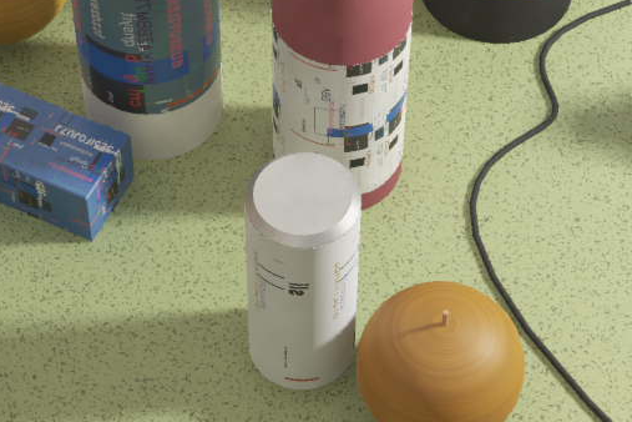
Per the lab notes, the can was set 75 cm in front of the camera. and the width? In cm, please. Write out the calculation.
Distance ~ 75.0 cm (from the question)
Edge pixels: (247, 271), (357, 271)
Span in pixels = 357 - 247 = 110 px
Focal length ~ 2080 px
Physical span = distance * span in pixels / focal length = 75.0 * 110 / 2080 = 4.0 cm
